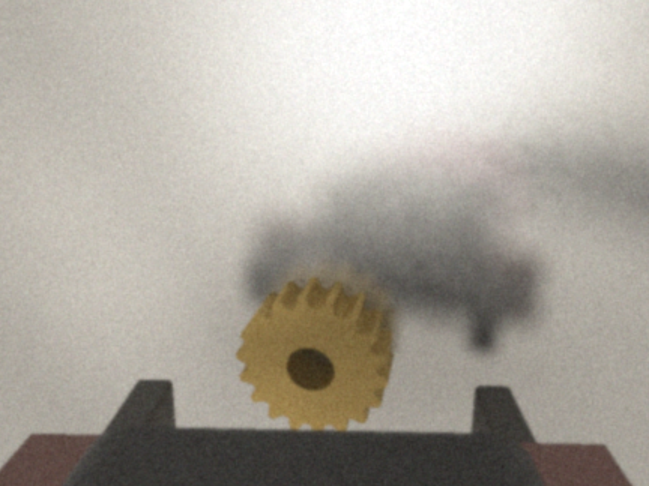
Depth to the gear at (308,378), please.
It's roughly 16 centimeters from the lens.
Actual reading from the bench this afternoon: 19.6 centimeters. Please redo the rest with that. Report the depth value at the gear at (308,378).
It's 19.6 centimeters, as stated.
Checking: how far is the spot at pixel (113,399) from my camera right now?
Depth: 23.5 centimeters.
